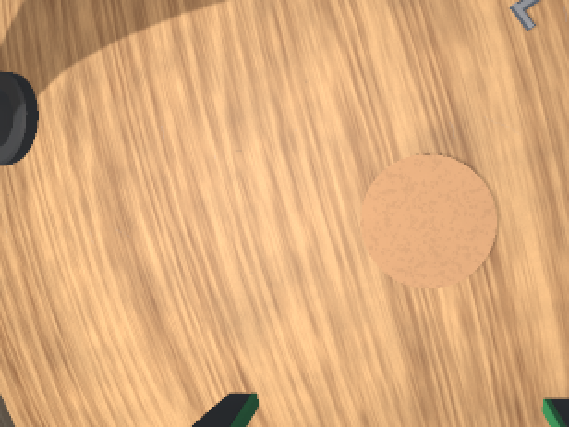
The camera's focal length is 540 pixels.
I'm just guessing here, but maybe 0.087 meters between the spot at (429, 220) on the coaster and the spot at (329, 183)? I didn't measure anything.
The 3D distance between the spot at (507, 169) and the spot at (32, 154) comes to 0.423 meters.
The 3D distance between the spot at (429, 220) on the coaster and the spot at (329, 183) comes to 0.079 meters.
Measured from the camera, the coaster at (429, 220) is 0.375 meters away.
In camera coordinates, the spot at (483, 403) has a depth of 0.387 meters.
